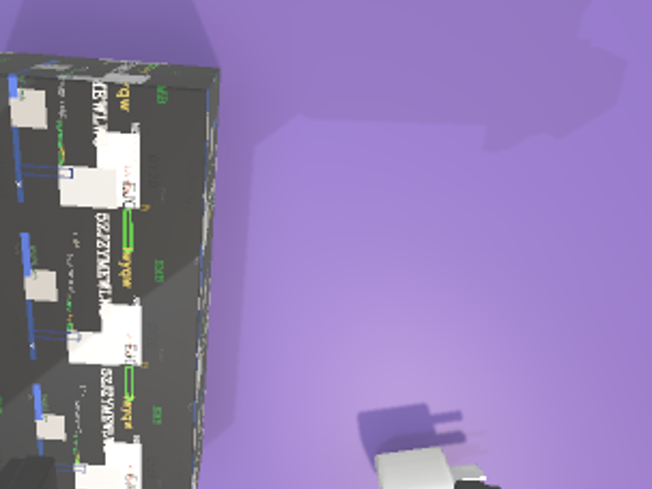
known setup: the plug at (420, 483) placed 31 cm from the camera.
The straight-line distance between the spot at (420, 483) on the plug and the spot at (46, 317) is 19.8 cm.
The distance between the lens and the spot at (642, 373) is 33.3 cm.
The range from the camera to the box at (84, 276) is 21.4 cm.
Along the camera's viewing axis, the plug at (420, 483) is 31 cm out.
